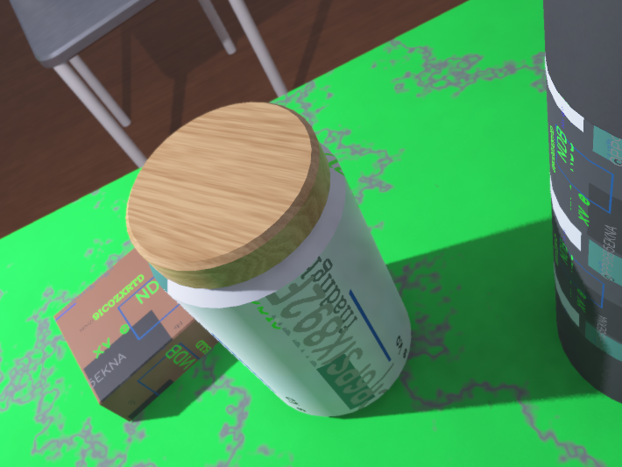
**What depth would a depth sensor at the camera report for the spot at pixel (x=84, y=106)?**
Approx. 1.889 meters.

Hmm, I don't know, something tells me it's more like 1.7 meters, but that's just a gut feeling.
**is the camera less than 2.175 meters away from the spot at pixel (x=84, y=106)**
Yes.

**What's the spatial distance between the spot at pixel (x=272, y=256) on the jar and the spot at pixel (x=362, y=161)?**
Approx. 0.191 meters.

